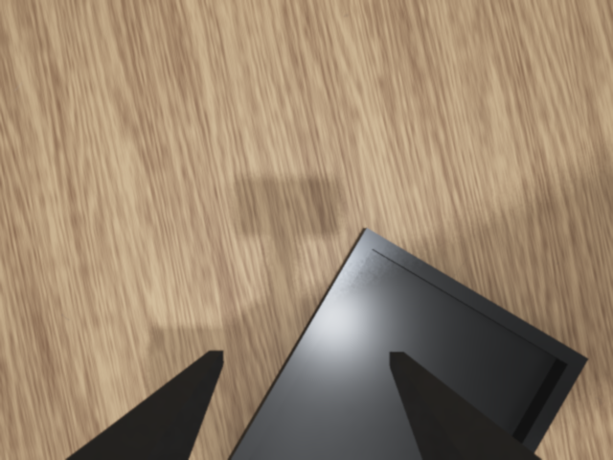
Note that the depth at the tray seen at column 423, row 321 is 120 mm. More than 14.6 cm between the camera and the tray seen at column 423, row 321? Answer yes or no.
No.
